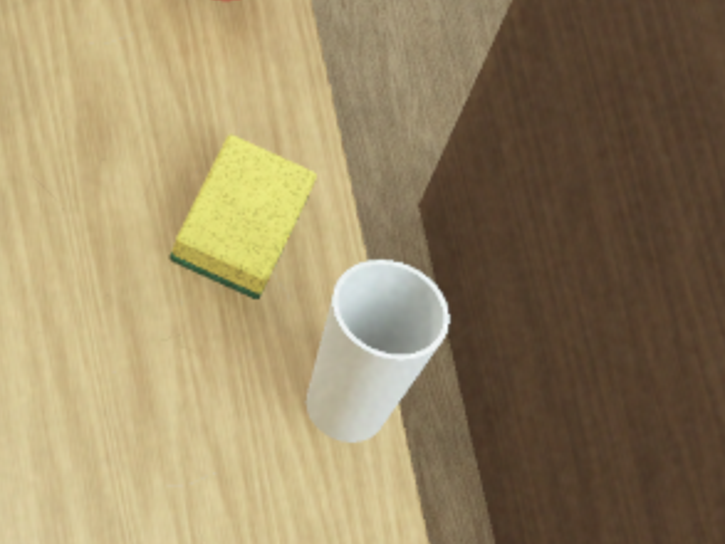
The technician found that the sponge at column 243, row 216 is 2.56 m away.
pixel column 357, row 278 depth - 2.46 m
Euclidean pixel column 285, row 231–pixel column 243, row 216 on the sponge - 0.03 m
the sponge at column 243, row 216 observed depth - 2.56 m
